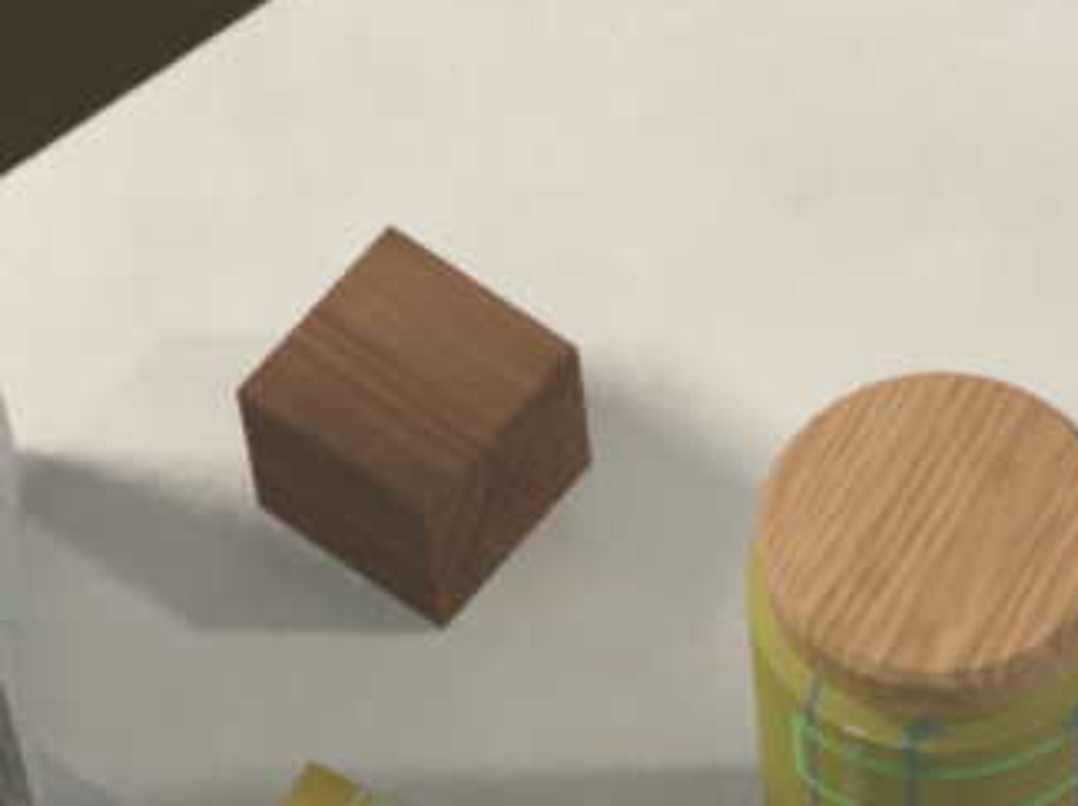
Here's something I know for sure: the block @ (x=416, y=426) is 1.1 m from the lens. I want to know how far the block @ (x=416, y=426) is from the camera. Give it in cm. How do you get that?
Distance = 110.0 cm (your figure)
There's nothing to calculate: the depth is 110.0 cm.
